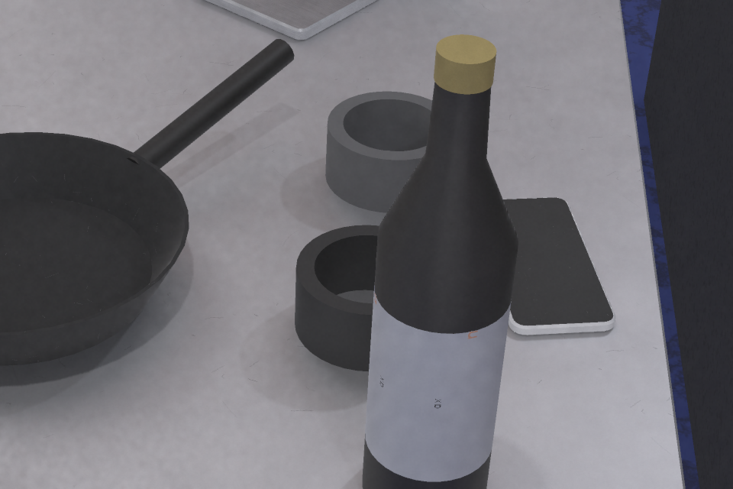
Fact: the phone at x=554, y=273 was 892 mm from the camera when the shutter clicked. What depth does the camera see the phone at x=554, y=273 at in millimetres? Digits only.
892
